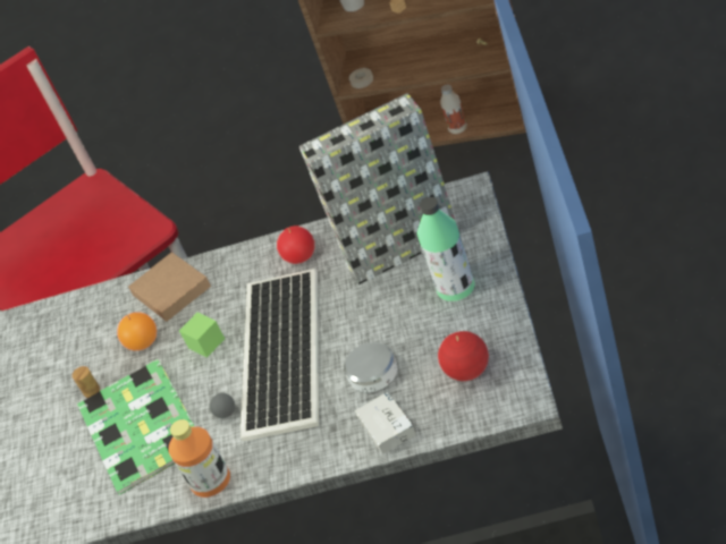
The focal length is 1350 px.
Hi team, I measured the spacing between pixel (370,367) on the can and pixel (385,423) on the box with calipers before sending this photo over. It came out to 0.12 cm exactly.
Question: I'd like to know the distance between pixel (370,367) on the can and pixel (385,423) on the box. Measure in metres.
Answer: I think there's been a mix-up: it looks like 0.12 m, not 0.12 cm.

